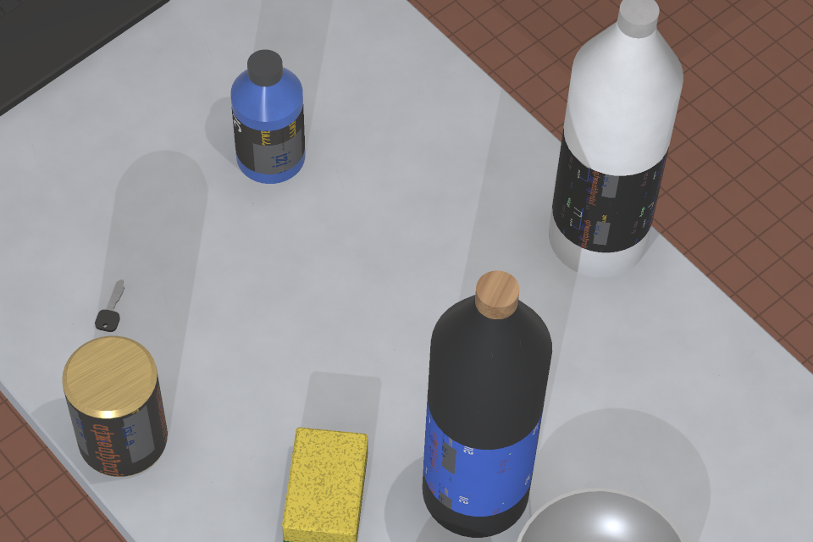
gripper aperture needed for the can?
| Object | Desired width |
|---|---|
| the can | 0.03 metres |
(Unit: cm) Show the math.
Distance ≈ 157.1 cm
Edge pixels: (71, 414), (161, 398)
Apparent size = sqrt((161 - 71)^2 + (414 - 398)^2) = 91 px
Focal length ≈ 2000 px
Physical size = distance * apparent size / focal length = 157.1 * 91 / 2000 = 7.1 cm
